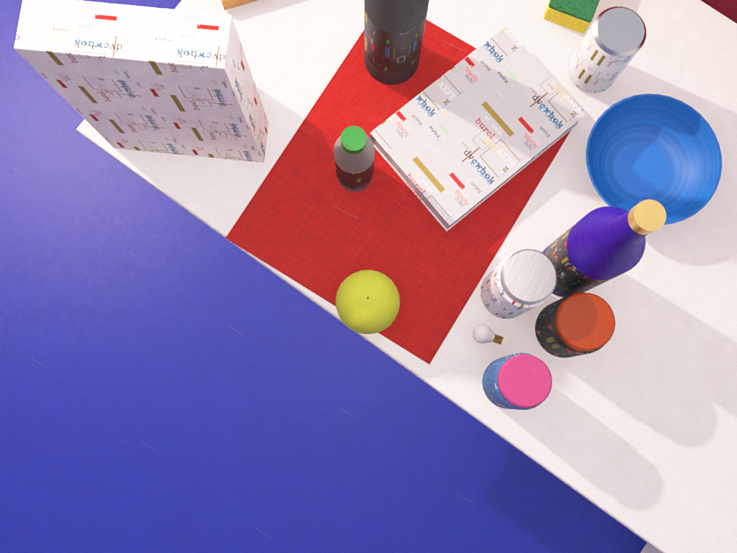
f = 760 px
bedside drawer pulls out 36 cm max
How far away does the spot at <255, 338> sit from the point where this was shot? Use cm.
179.4 cm

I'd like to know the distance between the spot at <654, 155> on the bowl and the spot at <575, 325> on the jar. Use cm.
30 cm

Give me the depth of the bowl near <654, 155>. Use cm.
102.9 cm

